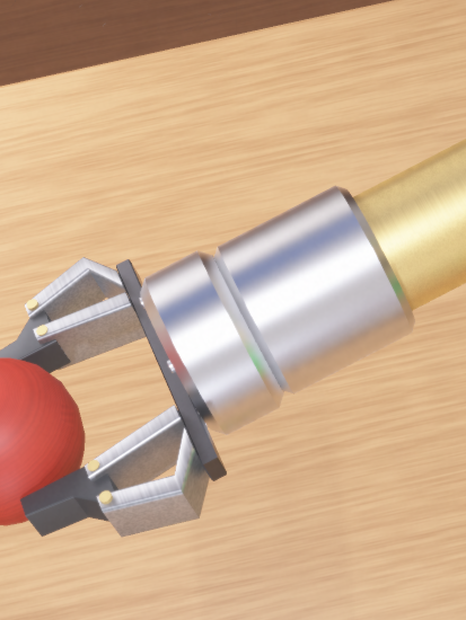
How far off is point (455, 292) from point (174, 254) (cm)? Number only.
14.1
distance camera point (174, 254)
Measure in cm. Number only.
95.5
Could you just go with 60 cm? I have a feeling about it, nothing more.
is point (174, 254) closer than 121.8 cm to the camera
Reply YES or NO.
YES
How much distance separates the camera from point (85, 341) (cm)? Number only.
71.6
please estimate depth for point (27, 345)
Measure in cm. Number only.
71.5
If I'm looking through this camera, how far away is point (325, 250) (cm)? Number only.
66.5
